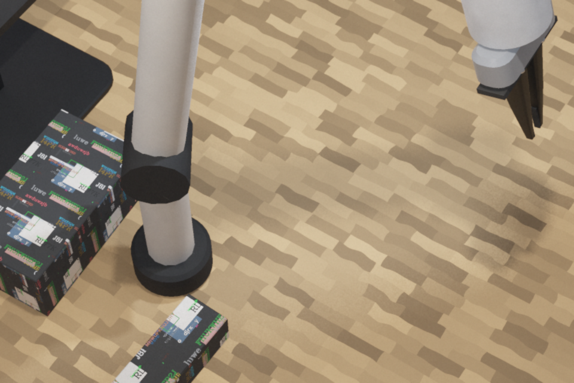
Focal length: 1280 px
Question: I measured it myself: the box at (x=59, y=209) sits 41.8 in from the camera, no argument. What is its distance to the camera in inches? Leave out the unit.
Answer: 41.8

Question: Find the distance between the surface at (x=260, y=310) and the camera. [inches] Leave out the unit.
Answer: 42.4

